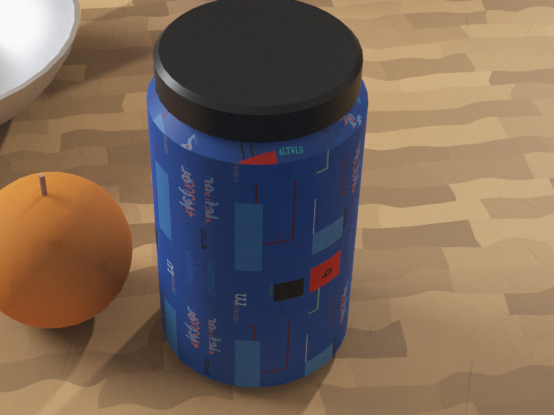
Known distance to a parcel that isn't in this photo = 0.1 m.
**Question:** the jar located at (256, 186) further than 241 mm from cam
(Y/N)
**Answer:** Y

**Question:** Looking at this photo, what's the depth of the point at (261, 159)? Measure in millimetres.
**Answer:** 369 mm

